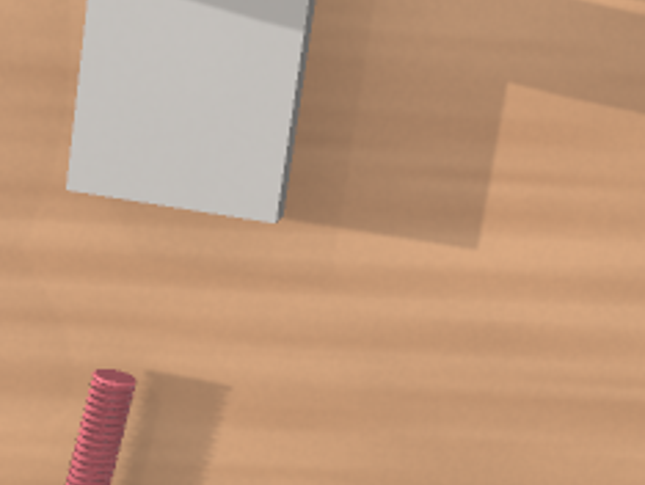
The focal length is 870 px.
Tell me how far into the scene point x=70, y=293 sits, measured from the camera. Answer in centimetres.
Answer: 10 cm
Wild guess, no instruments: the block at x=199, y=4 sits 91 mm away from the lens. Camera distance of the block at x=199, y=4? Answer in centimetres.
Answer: 8.6 cm
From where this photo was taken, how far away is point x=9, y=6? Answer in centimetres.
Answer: 9.8 cm
